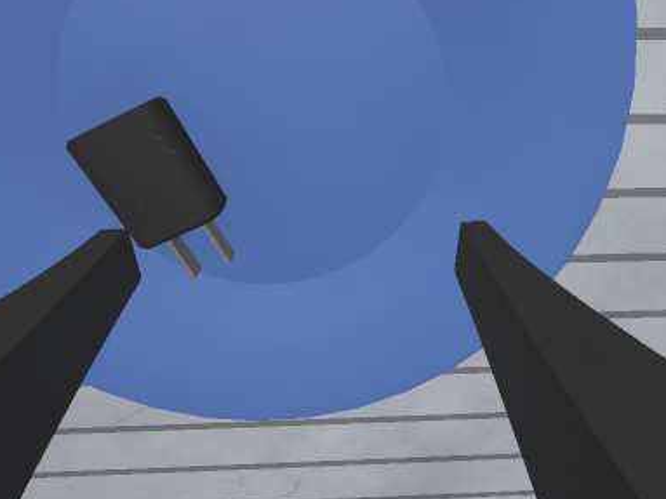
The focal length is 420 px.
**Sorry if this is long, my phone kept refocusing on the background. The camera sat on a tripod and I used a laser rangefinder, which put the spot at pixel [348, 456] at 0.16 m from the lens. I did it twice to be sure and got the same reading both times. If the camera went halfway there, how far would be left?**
Going by the figure you gave, it's 0.08 m.

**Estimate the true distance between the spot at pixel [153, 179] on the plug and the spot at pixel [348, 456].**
I get 0.119 m.

